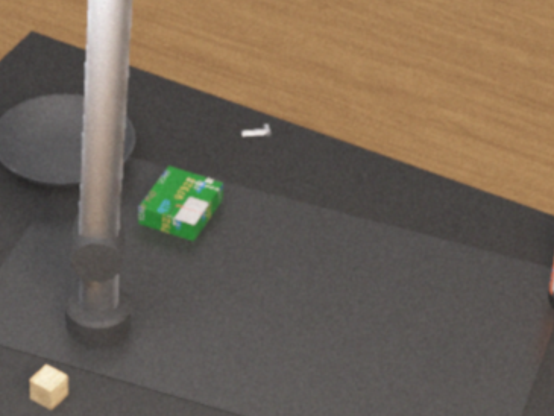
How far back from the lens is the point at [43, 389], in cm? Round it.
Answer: 217 cm
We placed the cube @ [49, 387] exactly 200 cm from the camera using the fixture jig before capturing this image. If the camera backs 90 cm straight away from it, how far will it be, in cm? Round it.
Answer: 290 cm
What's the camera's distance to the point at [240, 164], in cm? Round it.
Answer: 231 cm
